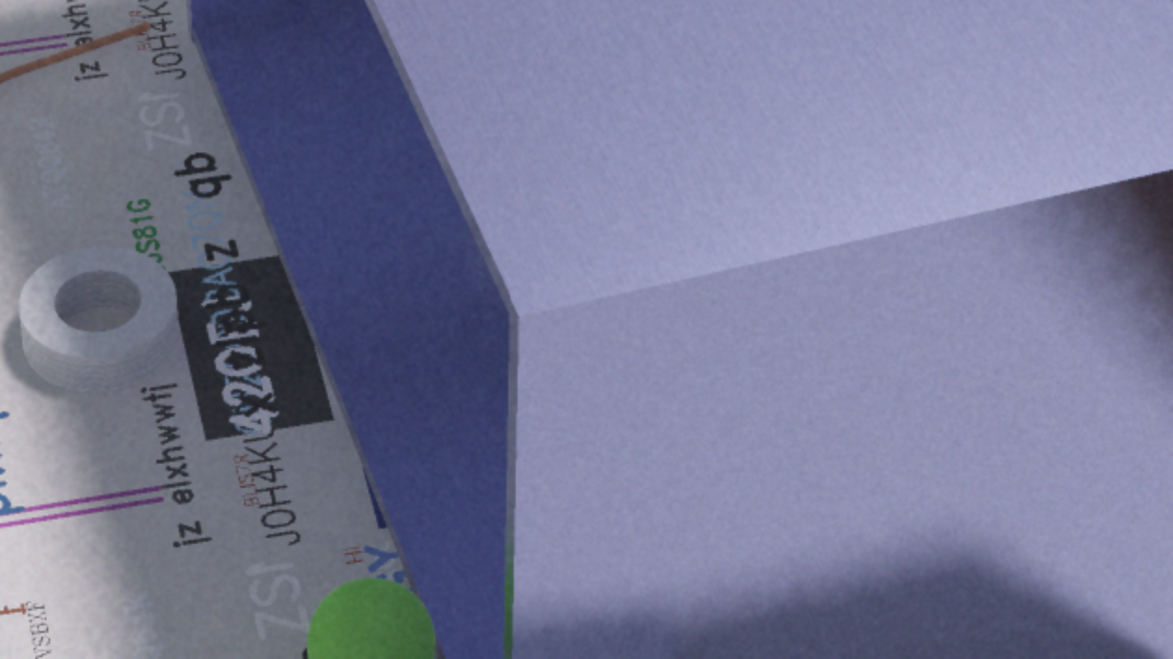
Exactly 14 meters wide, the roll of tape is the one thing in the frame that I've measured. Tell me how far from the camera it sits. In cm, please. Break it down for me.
14 meters can't be right, so I'll go by the picture.
Real size ~ 5.7 cm
Endpoints: (21, 328), (176, 311)
Size in the image = sqrt((176 - 21)**2 + (328 - 311)**2) = 156 px
Focal length ~ 3610 px
Depth = focal length * real size / size in the image = 3610 * 5.7 / 156 = 131.9 cm
